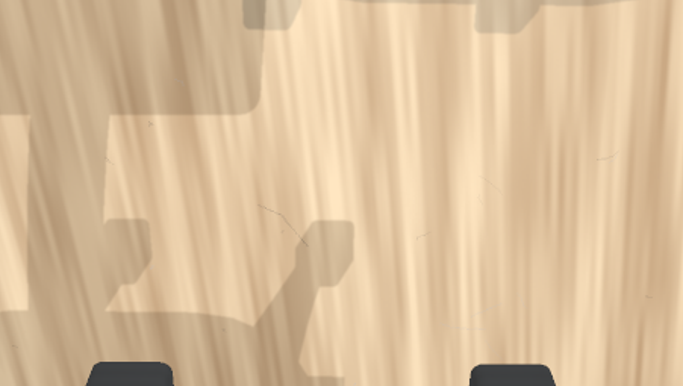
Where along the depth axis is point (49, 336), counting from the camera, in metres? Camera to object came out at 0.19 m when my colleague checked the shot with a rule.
0.19 m.

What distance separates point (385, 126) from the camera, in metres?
0.171 m.

